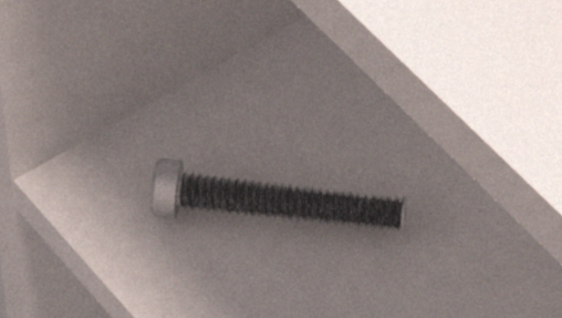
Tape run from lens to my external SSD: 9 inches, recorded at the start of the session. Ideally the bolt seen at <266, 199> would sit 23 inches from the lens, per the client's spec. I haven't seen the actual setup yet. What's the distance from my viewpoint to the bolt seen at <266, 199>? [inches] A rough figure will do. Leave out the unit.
25
